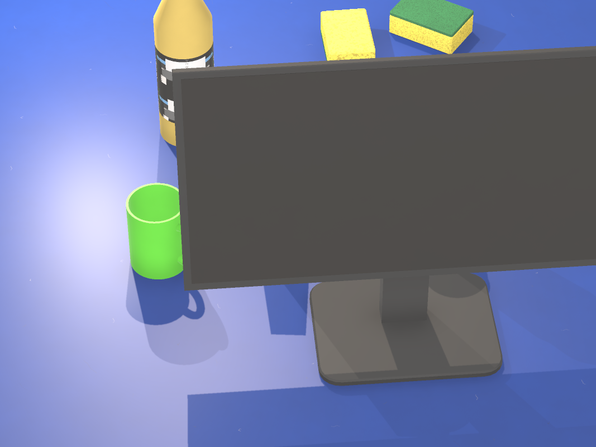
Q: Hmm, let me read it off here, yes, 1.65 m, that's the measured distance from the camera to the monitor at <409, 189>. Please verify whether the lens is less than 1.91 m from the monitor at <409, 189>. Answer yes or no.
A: yes
